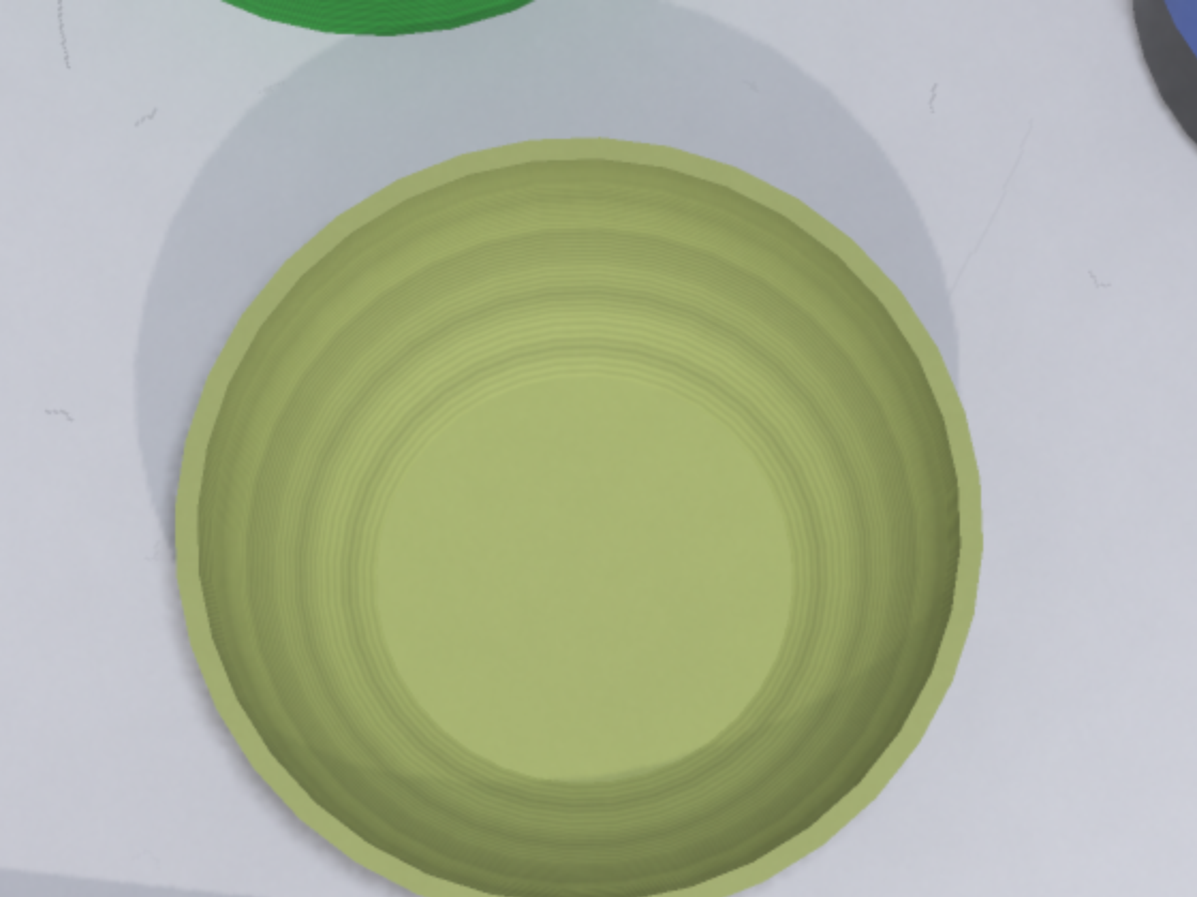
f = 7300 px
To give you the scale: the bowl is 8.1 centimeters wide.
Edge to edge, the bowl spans 8.1 centimeters.
